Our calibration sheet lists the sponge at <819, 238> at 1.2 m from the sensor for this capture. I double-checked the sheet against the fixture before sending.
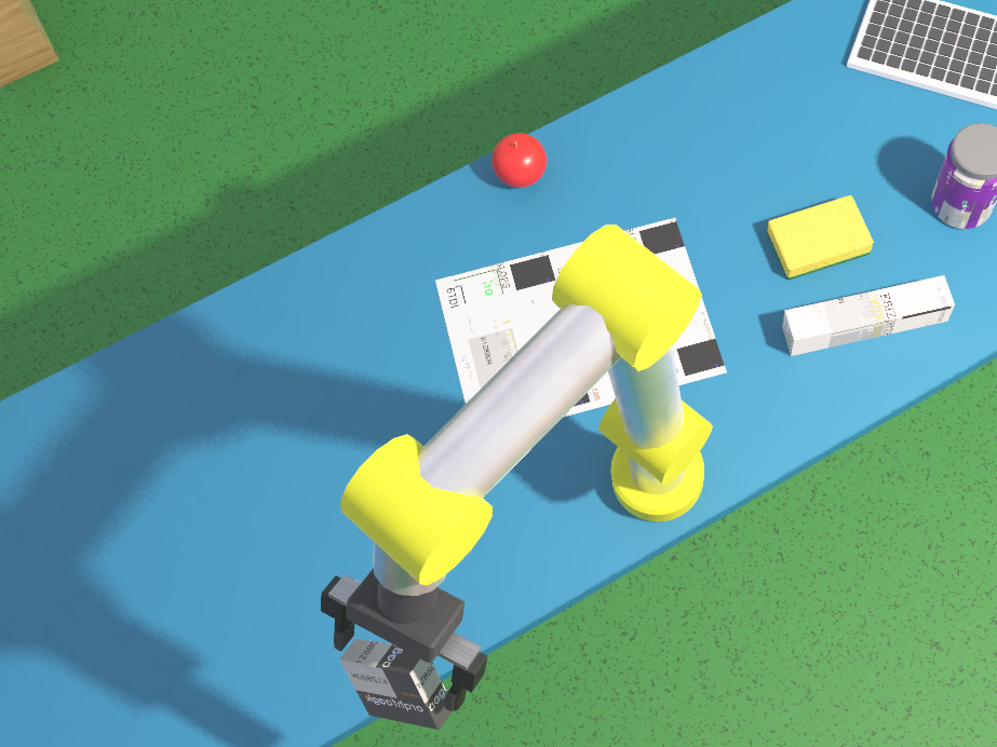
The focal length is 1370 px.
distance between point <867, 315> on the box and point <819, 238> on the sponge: 0.1 m.
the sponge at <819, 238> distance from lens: 1.2 m.
